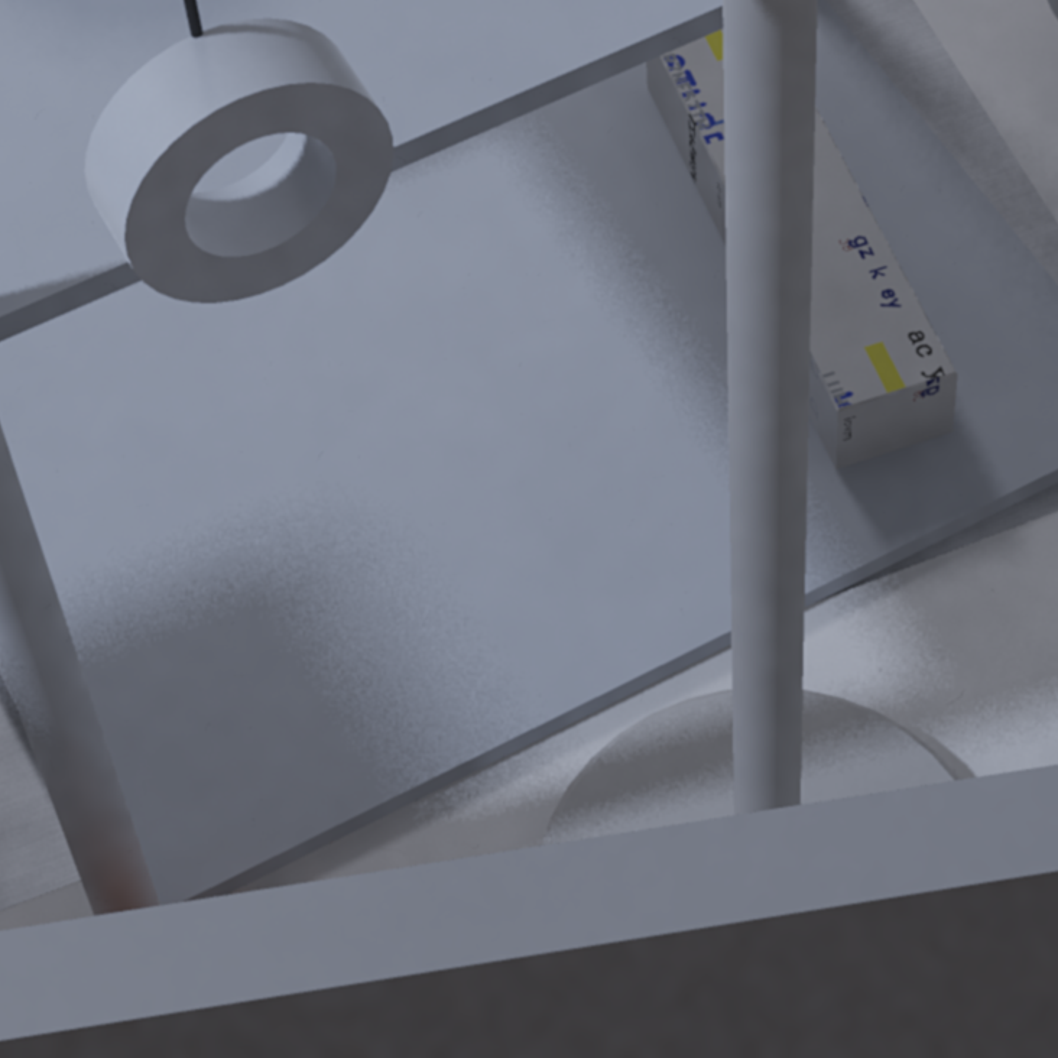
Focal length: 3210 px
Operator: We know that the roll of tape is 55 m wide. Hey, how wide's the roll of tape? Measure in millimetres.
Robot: That 55 m doesn't fit this picture. I'd estimate 55 mm.
